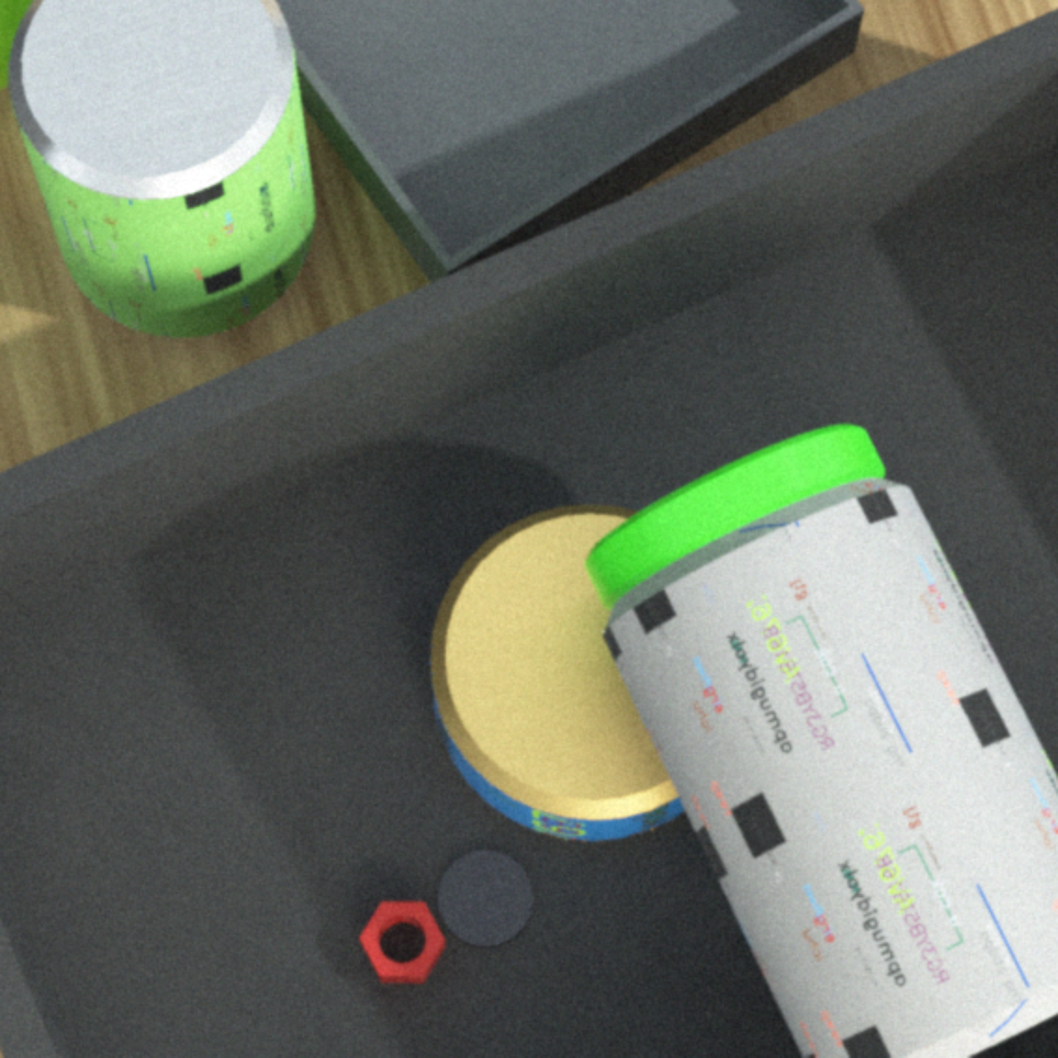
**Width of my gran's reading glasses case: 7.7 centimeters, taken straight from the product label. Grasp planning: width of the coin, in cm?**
2.5 centimeters

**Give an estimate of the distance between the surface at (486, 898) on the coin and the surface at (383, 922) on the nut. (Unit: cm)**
Roughly 2.9 centimeters in a straight line.

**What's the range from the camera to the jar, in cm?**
Roughly 76.2 centimeters from the viewpoint.

